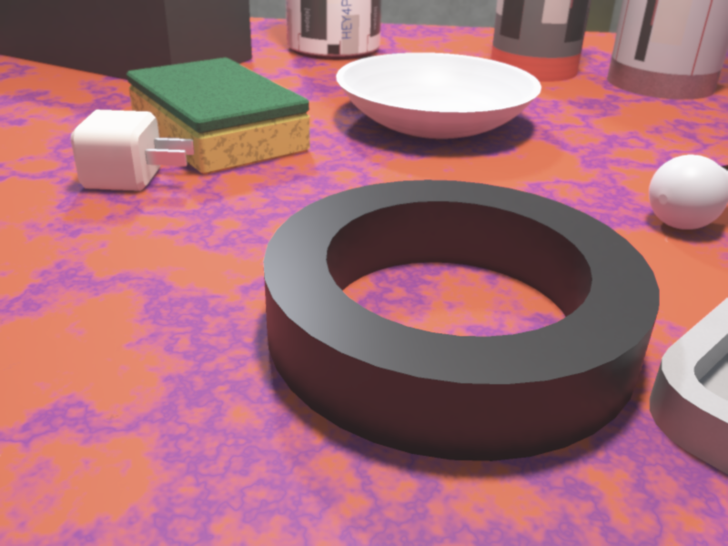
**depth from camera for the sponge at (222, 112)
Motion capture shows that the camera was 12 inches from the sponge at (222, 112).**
12 inches

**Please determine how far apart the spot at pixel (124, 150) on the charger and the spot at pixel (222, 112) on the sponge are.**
about 1.9 inches

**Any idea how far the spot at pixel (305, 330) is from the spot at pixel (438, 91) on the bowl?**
about 10.5 inches

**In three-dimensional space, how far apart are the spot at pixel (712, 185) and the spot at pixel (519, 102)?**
about 4.2 inches

